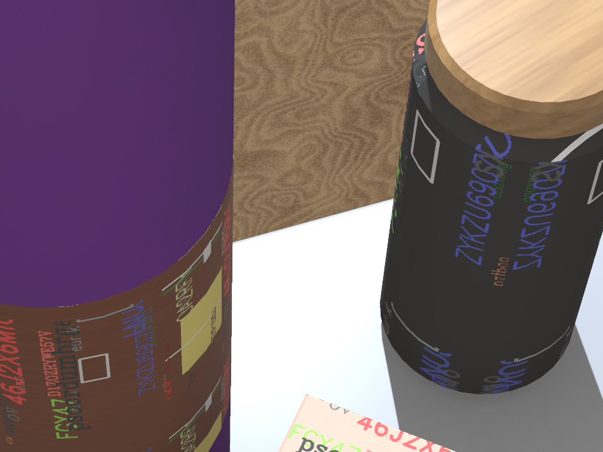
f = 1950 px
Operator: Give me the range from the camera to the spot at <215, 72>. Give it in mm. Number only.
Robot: 418
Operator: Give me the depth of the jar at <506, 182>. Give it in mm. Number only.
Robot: 514
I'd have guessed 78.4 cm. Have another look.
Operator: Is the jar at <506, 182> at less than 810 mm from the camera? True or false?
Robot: true
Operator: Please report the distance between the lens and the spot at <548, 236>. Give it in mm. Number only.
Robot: 537
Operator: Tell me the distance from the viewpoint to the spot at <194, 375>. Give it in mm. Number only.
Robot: 511
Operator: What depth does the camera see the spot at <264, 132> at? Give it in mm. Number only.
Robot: 1239
